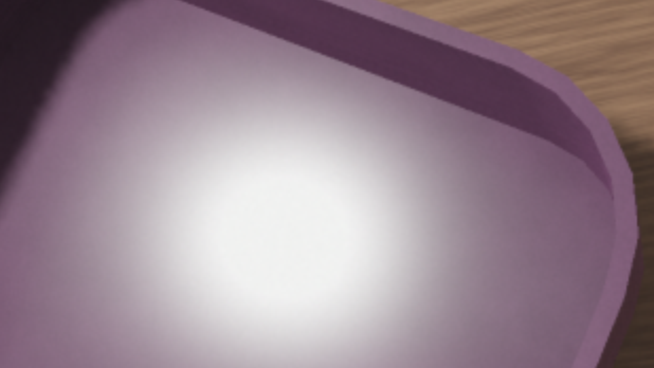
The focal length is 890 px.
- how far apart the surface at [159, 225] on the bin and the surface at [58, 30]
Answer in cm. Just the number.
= 8.5
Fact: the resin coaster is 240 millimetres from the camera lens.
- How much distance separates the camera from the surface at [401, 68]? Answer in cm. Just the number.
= 25.6
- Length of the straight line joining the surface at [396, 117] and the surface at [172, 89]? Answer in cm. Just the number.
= 8.1
